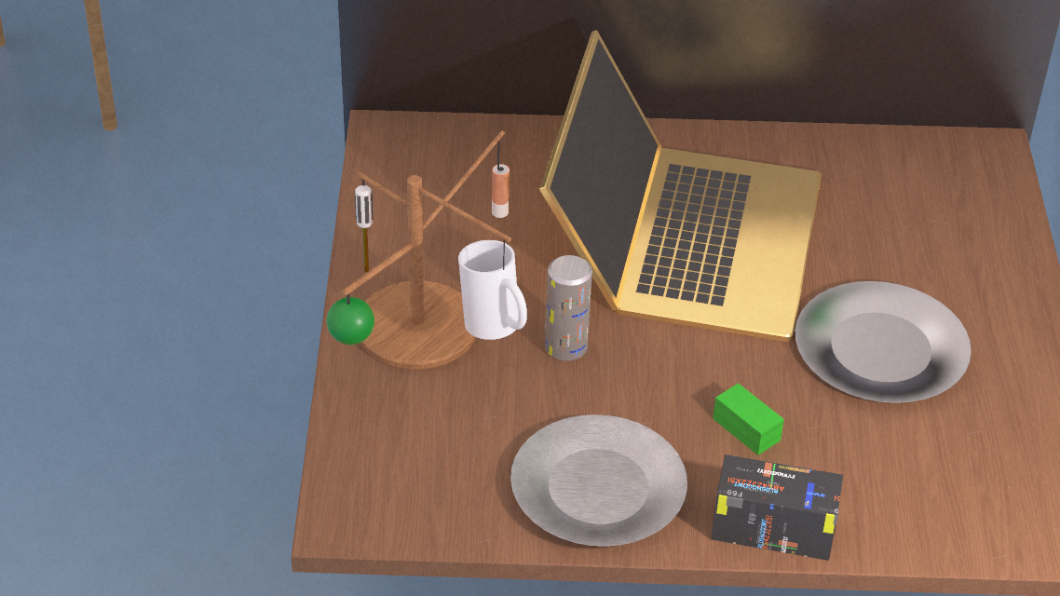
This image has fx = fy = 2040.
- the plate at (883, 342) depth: 2.5 m
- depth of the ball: 2.4 m
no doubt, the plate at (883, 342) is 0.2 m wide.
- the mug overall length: 0.1 m
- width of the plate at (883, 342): 0.2 m
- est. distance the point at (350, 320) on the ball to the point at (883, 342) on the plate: 0.6 m
